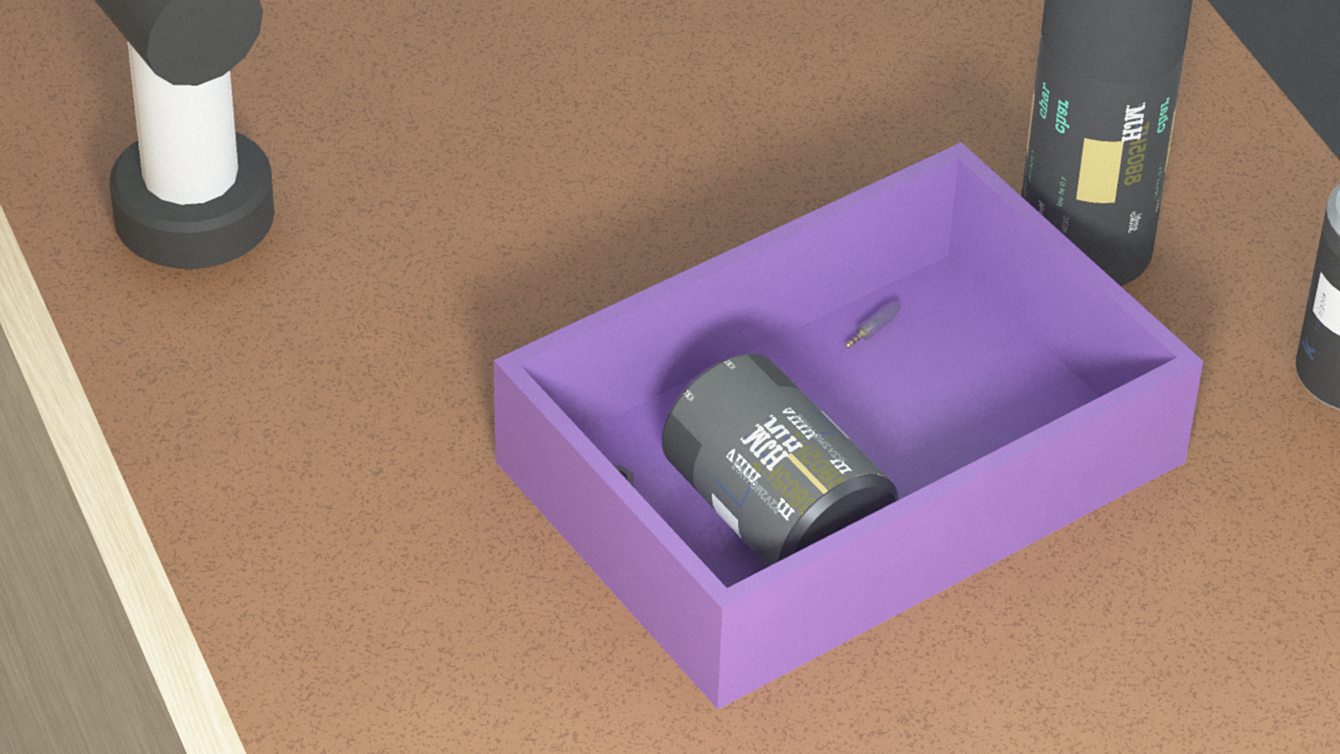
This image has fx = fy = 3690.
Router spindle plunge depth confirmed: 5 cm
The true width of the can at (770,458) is 7 cm.
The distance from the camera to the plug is 198 cm.
